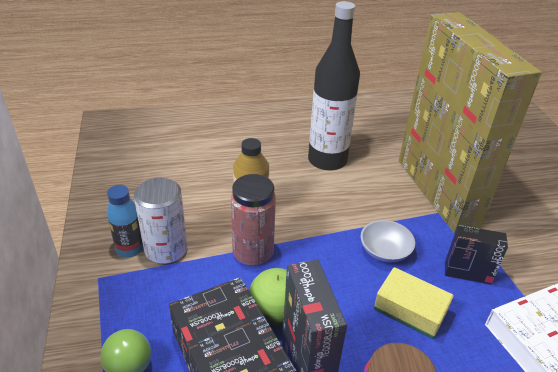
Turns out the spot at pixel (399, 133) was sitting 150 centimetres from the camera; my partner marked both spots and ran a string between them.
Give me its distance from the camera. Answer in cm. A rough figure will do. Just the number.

150

